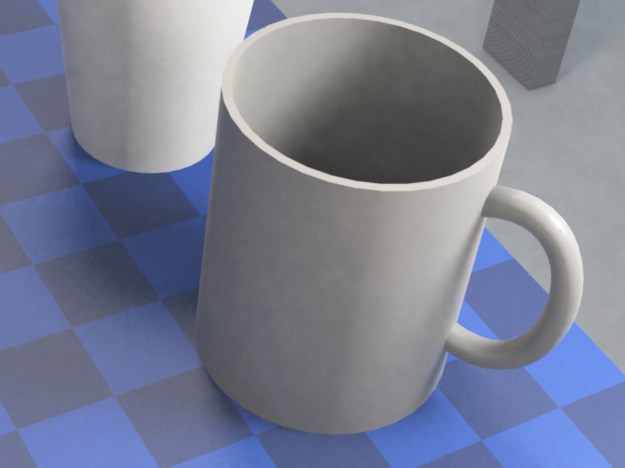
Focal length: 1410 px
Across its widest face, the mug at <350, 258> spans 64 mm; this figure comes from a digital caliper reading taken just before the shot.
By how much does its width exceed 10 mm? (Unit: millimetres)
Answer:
54 mm
